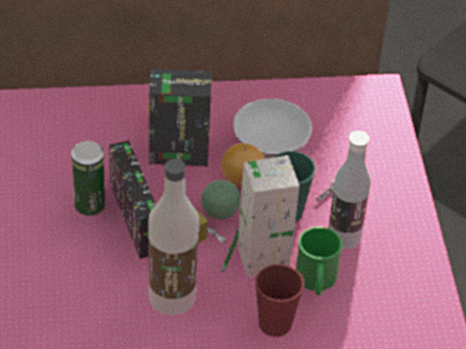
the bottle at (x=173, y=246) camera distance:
2.22 m
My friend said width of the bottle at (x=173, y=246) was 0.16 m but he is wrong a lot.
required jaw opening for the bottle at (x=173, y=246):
0.07 m
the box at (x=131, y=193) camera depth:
2.38 m
